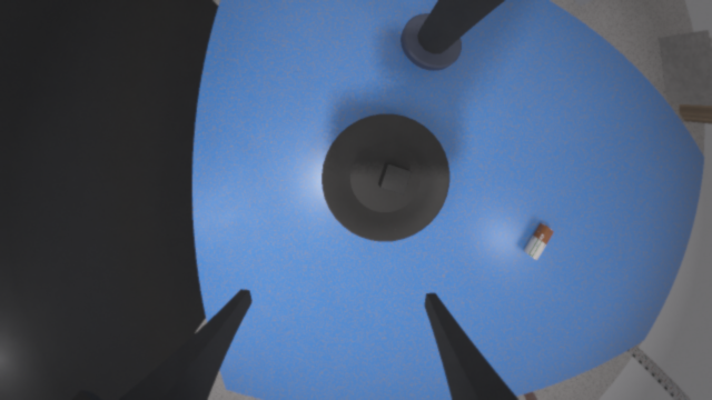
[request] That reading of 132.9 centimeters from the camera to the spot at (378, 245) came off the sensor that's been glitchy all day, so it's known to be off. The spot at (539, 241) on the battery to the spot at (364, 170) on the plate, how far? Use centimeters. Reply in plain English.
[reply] It's about 33.2 centimeters.
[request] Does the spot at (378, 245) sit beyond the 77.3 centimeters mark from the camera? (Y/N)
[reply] N.
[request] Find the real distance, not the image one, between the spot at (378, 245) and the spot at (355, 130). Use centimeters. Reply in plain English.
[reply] ~17.7 centimeters
